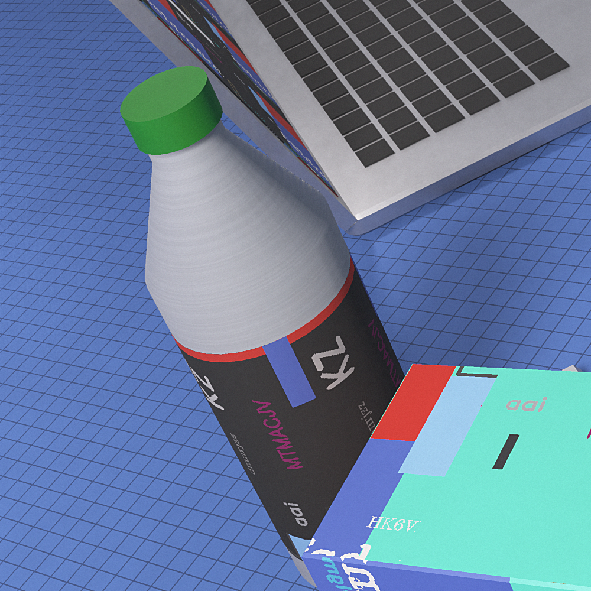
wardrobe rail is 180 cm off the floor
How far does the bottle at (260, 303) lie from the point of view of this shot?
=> 56.5 cm
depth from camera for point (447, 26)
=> 92.6 cm
